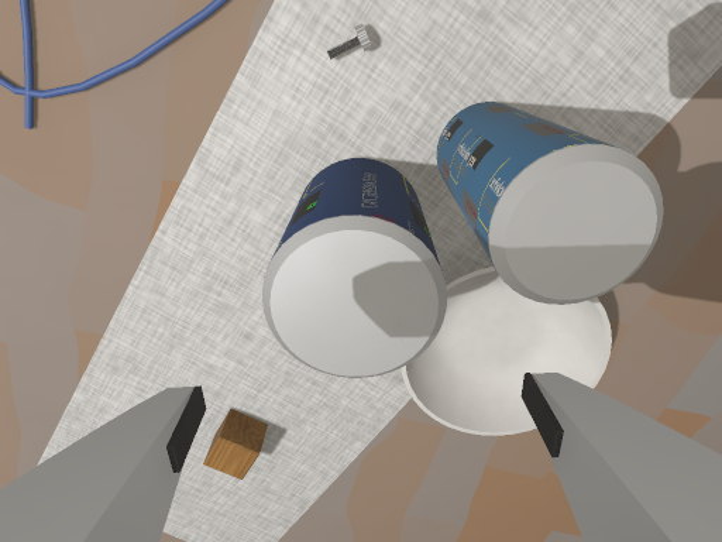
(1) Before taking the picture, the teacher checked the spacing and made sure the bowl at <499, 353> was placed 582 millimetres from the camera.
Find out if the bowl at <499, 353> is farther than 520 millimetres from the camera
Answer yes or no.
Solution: yes
